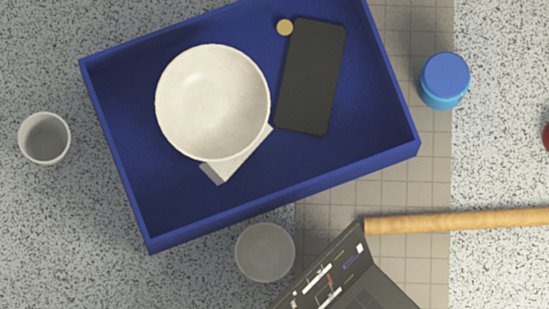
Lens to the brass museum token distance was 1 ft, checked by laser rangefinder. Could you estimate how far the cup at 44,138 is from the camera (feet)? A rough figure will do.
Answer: 14
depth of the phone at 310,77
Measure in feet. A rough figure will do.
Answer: 14
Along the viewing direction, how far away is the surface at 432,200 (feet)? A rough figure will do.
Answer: 14
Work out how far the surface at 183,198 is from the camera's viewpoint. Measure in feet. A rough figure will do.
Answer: 14
